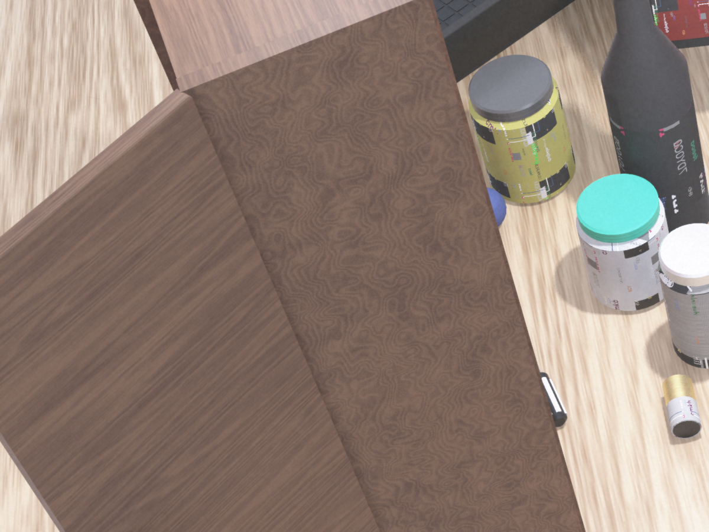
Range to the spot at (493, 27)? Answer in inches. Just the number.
72.5
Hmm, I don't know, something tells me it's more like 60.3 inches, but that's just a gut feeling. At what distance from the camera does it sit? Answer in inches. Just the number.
72.5
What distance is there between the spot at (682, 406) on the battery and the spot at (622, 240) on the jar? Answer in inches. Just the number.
6.1
